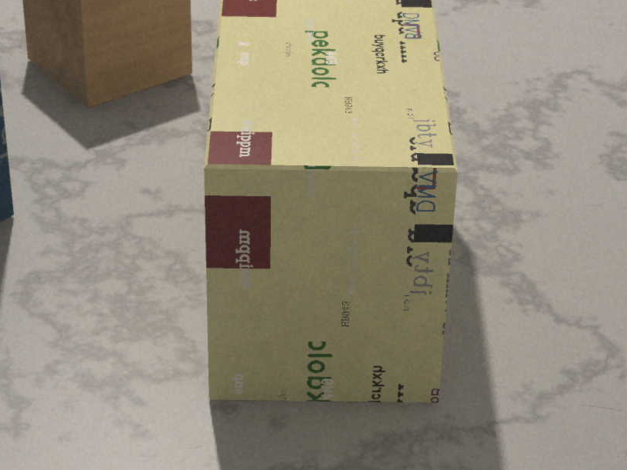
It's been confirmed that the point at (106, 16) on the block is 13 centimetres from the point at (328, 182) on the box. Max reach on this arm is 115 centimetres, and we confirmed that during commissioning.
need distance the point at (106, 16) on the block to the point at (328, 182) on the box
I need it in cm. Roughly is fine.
13 centimetres

